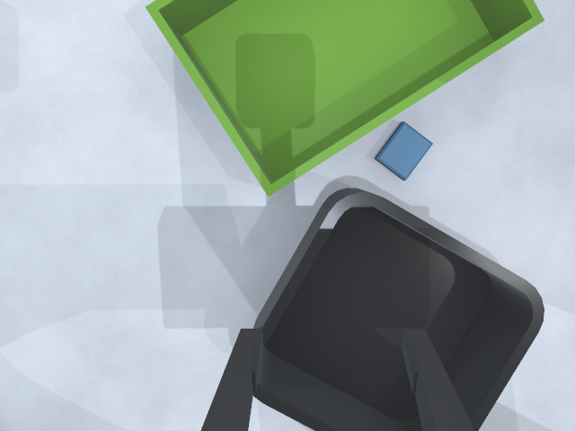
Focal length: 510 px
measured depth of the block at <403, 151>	26.3 cm.
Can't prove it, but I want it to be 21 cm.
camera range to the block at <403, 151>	26.3 cm.
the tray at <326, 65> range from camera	26.6 cm.
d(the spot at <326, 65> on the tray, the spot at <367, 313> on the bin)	13.5 cm.
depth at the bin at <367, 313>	27.8 cm.
